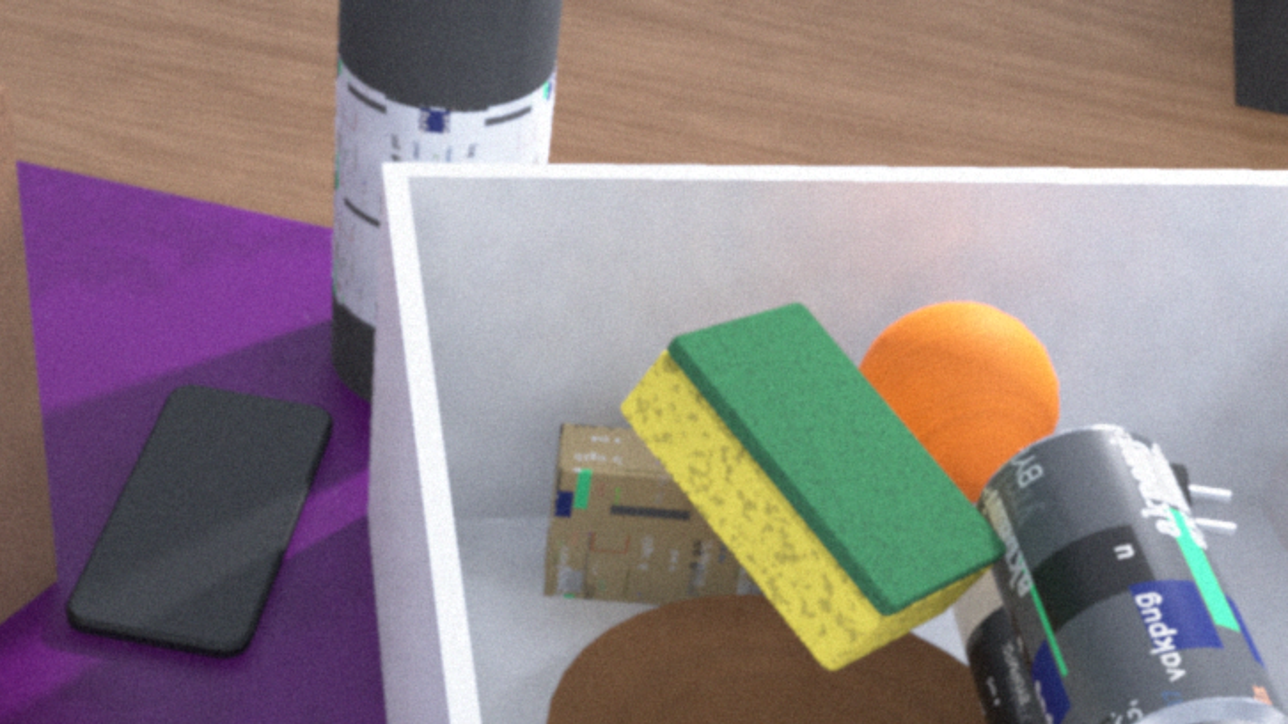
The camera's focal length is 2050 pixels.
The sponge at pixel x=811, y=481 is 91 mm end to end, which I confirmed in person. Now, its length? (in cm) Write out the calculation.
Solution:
True size: about 9.1 cm (given)
So the length is 9.1 cm.
